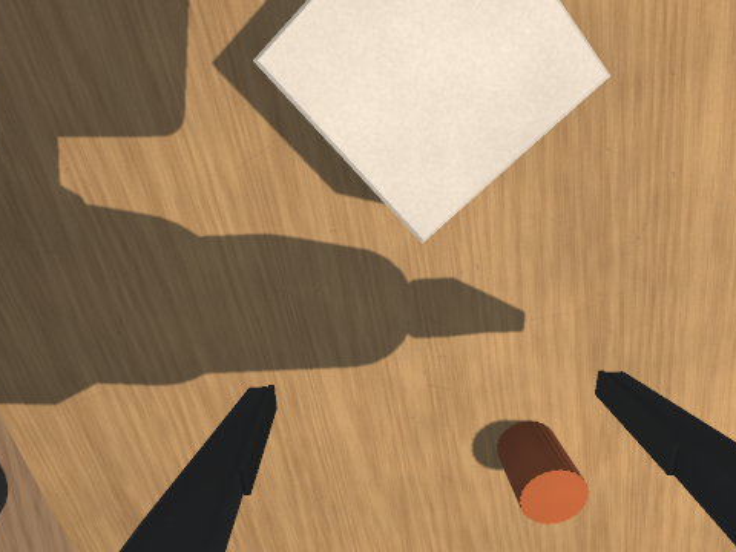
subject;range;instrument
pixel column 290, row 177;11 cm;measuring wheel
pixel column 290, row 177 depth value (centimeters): 11
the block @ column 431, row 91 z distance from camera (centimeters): 6.7
